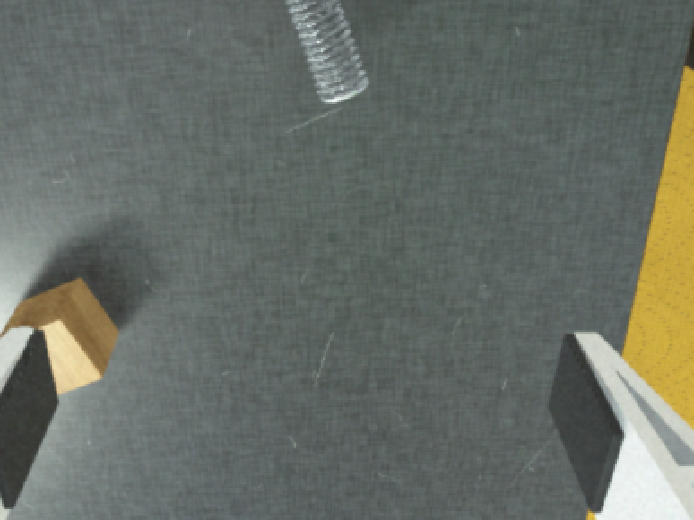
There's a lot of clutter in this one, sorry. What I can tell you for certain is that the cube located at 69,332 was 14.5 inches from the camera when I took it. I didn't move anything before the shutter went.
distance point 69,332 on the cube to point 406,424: 8.5 inches
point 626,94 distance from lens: 14.4 inches
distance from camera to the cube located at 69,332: 14.5 inches
